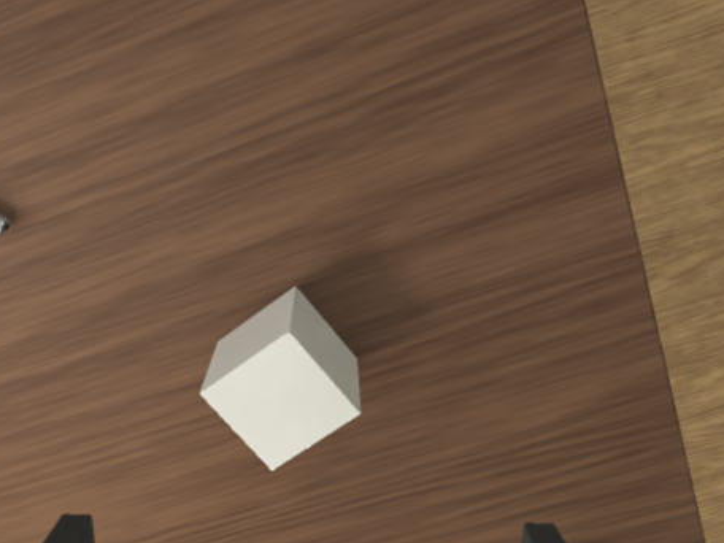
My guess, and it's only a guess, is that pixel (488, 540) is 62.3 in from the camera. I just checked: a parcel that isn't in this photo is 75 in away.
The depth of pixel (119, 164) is 12.4 in.
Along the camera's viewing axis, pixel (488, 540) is 15.9 in out.
